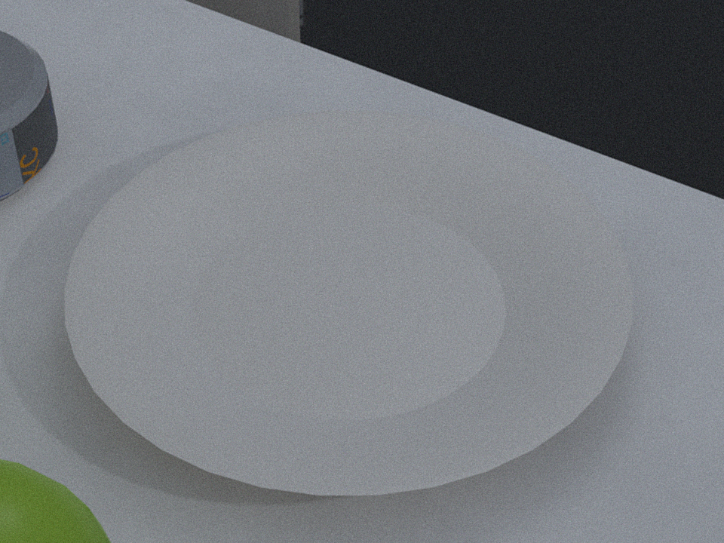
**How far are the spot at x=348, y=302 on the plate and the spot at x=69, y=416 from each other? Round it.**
10 cm

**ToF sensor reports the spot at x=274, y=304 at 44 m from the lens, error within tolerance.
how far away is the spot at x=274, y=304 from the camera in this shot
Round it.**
That 44 m doesn't fit this picture. I'd estimate 44 cm.

